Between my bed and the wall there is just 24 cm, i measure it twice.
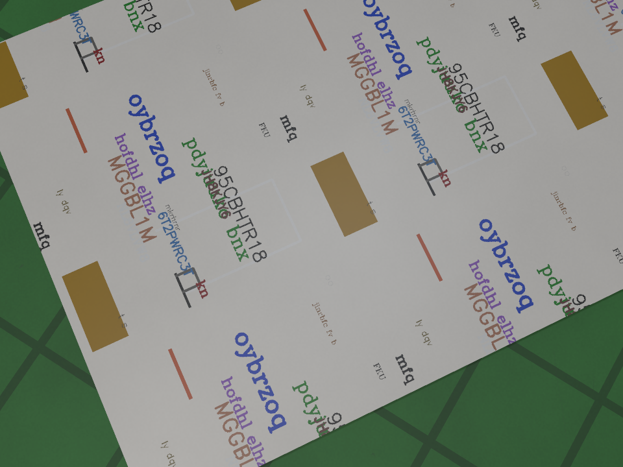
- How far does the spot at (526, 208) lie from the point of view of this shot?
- 22.9 cm
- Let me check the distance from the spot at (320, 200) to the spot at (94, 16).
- 9.9 cm
